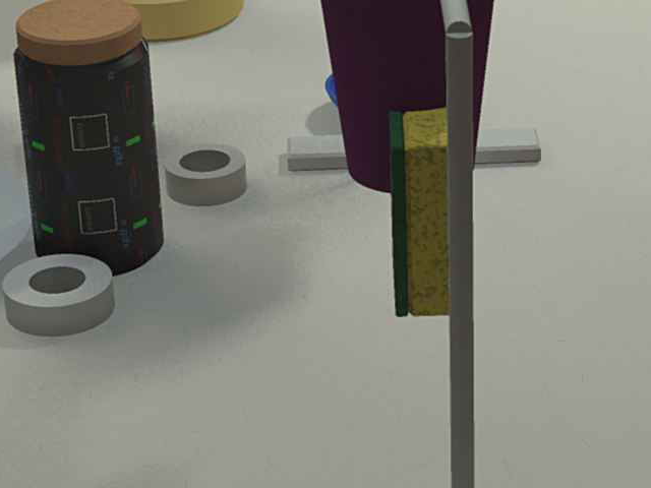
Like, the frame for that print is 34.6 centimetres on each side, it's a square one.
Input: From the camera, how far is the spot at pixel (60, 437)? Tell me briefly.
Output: The camera is 111.7 centimetres from the spot at pixel (60, 437).
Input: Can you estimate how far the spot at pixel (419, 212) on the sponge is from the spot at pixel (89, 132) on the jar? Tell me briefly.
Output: Around 31.3 centimetres.
